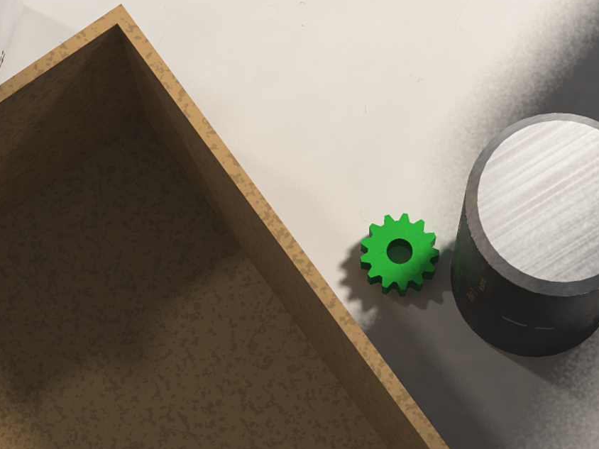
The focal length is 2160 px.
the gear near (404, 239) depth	859 mm
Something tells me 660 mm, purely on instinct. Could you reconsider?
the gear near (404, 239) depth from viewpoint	859 mm
